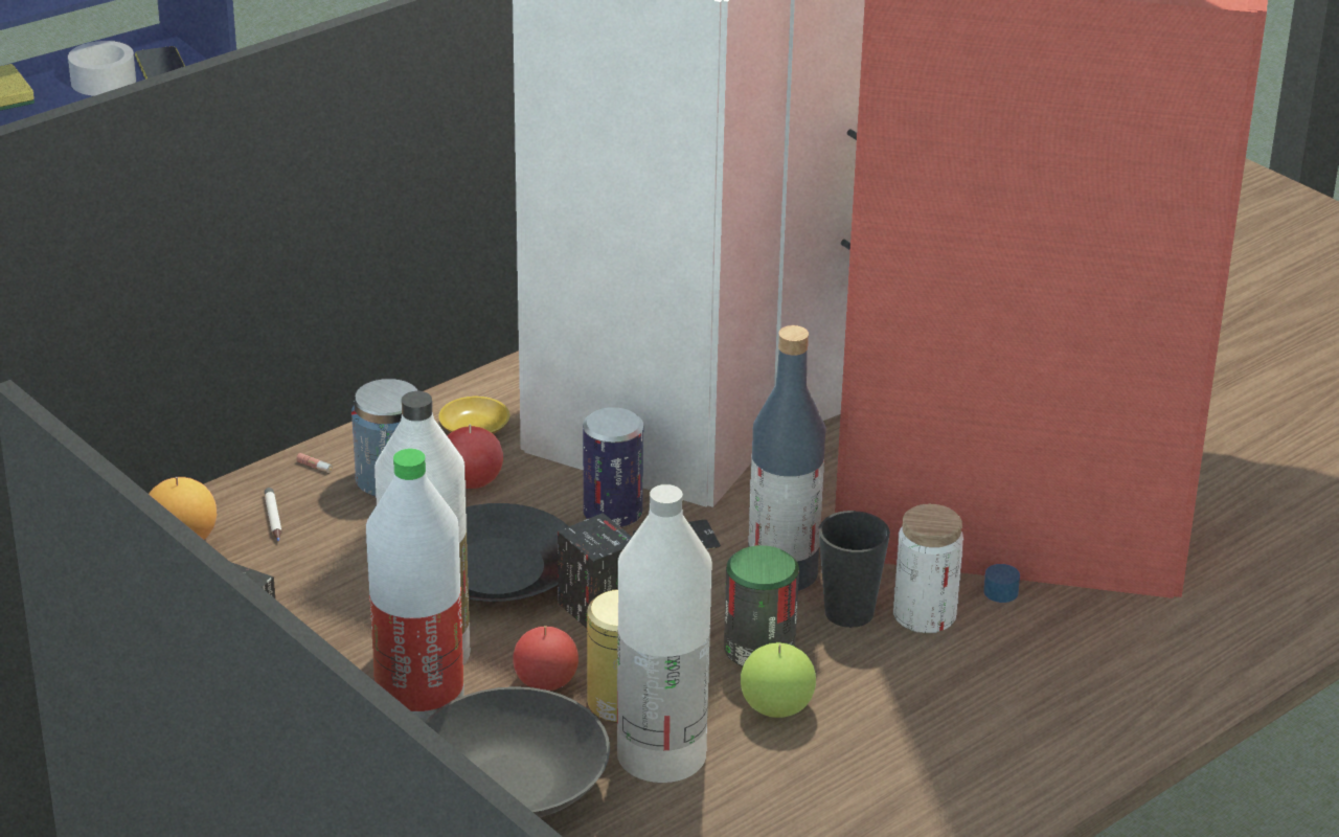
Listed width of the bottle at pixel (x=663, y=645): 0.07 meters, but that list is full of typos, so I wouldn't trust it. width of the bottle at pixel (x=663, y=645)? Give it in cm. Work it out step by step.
Depth: about 260.2 cm
Endpoints: (617, 632), (709, 634)
Apparent size = sqrt((709 - 617)^2 + (634 - 632)^2) = 92 px
Focal length: about 2750 px
Actual size = depth * apparent size / focal length = 260.2 * 92 / 2750 = 8.7 cm
